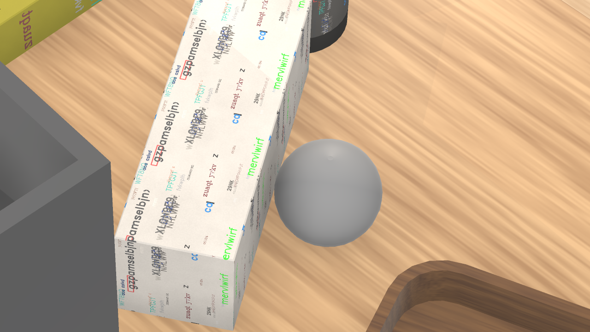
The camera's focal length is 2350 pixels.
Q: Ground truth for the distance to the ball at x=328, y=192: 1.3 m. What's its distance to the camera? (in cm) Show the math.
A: Depth ≈ 130.0 cm (as stated)
So the depth is 130.0 cm.
